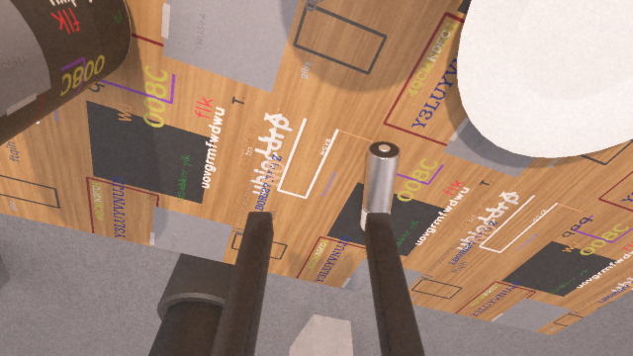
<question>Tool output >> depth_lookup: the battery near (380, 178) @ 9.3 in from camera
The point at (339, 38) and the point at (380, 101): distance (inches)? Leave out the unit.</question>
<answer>2.1</answer>
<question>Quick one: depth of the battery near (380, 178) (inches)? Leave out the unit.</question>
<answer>9.3</answer>
